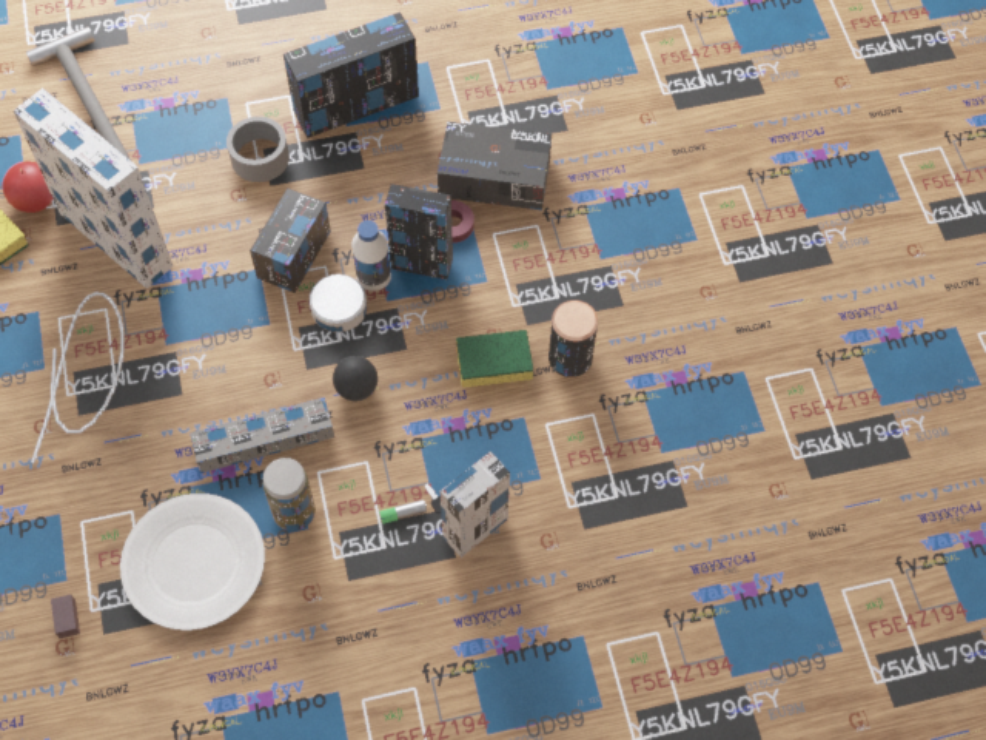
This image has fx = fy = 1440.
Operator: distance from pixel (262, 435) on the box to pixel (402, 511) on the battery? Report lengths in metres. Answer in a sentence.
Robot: I'd say 0.23 m.
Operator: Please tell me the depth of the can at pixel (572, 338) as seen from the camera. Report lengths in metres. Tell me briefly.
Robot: Somewhere near 2.04 m.
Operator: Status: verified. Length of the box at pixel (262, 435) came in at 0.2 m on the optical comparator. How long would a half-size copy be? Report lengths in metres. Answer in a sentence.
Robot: Going by the figure you gave, it's 0.1 m.
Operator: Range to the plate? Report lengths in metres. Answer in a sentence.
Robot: The depth is 2.05 m.
